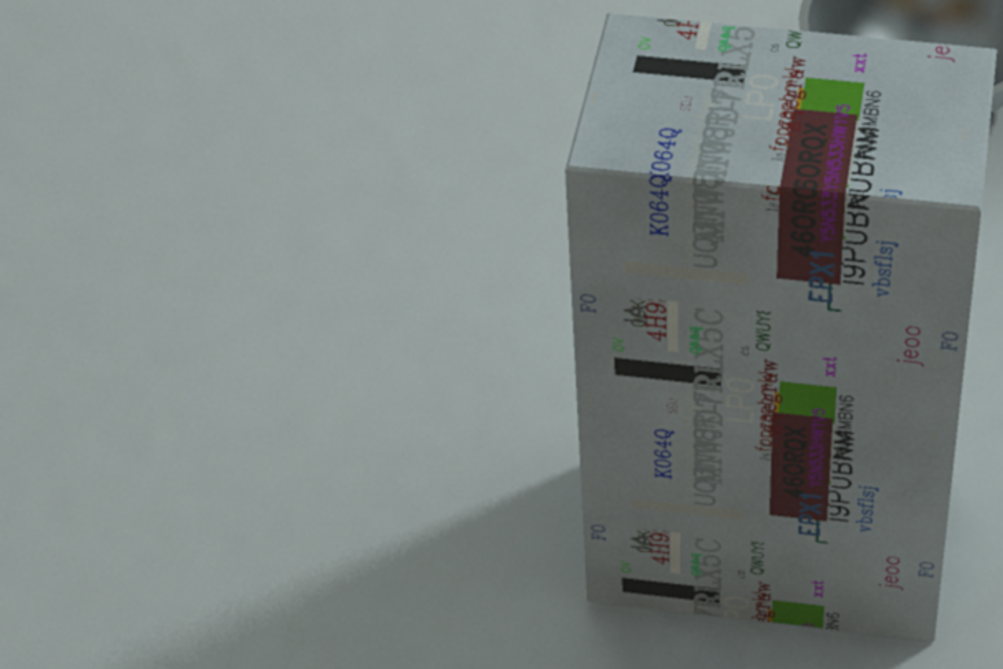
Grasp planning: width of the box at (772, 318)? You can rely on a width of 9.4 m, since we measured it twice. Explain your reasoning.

9.4 m can't be right, so I'll go by the picture.
Distance from the camera ≈ 60.2 cm
Endpoints: (572, 305), (966, 345)
Apparent span = √((966 - 572)² + (345 - 305)²) = 396 px
Focal length ≈ 2530 px
Physical span = distance from the camera · apparent span / focal length = 60.2 · 396 / 2530 = 9.4 cm
